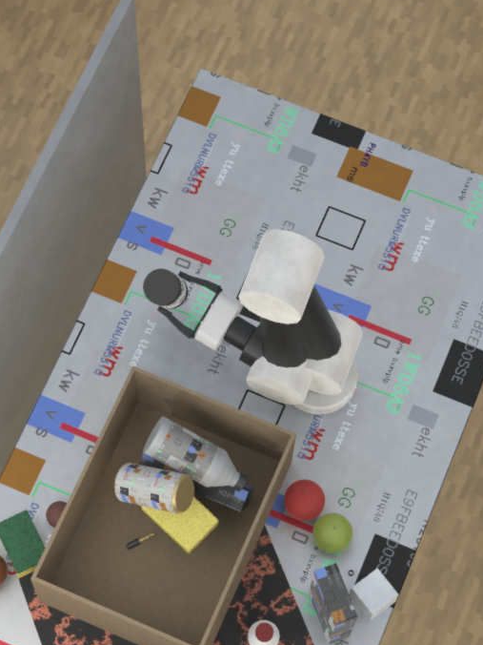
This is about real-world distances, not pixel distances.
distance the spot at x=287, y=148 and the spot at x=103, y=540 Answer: ~0.83 metres
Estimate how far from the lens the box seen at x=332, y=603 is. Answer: ~2.81 metres
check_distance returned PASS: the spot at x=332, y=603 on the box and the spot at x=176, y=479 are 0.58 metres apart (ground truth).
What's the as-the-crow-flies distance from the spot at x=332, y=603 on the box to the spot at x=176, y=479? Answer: 0.58 metres
